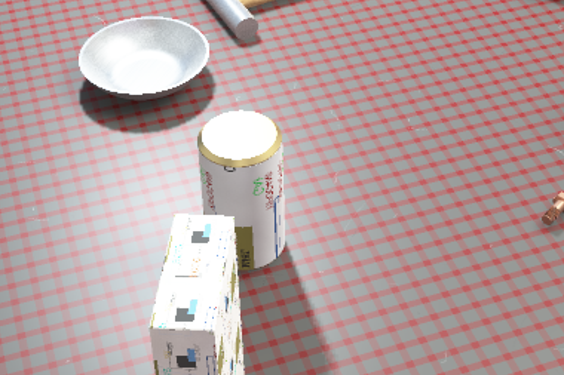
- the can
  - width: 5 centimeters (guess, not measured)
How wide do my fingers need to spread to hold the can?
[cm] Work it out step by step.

Distance from the camera ≈ 90.3 cm
Edges: (202, 192), (282, 188)
Size in pixels = √((282 - 202)² + (192 - 188)²) = 80 px
Focal length ≈ 1150 px
Actual size = distance from the camera · size in pixels / focal length = 90.3 · 80 / 1150 = 6.3 cm
